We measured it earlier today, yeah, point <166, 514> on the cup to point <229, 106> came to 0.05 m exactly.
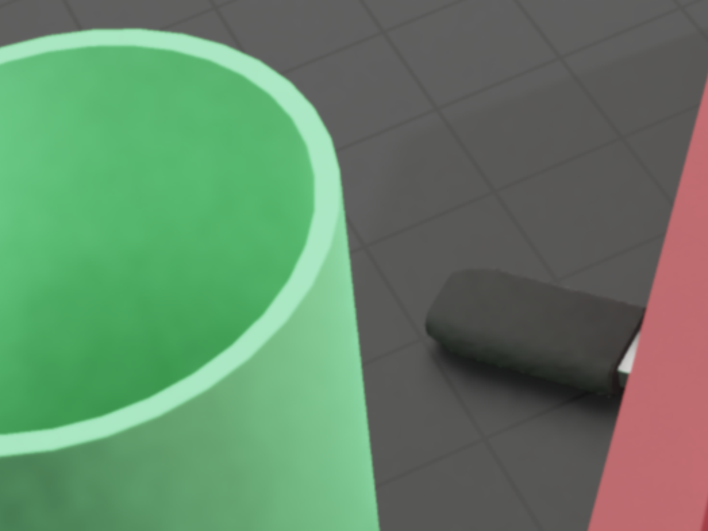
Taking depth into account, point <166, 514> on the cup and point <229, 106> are 0.05 m apart.
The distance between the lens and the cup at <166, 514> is 0.25 m.
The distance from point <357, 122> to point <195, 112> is 0.13 m.
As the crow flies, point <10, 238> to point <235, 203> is 0.03 m.
